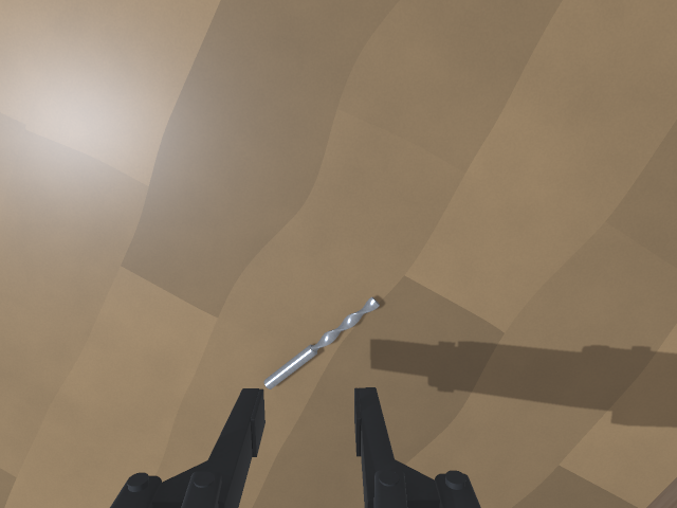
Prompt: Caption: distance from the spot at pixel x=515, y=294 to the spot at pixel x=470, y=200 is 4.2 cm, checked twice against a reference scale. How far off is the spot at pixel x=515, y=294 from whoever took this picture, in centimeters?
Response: 18.5 cm from the camera.

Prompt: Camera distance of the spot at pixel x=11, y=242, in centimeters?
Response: The camera is 19.8 cm from the spot at pixel x=11, y=242.

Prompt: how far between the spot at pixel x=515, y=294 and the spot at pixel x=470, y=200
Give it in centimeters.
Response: 4.2 cm

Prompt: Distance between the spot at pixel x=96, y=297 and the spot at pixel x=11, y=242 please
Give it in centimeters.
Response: I get 4.1 cm.

